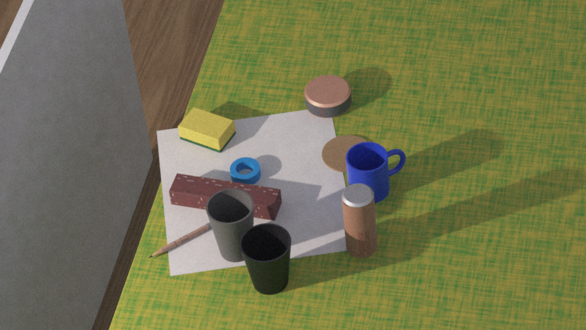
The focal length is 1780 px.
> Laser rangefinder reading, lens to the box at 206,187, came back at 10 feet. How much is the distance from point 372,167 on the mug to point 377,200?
It comes to 0.2 feet.
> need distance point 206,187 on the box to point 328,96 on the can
I get 1 foot.
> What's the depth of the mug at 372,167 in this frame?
10.1 feet.
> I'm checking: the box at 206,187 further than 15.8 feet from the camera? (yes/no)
No
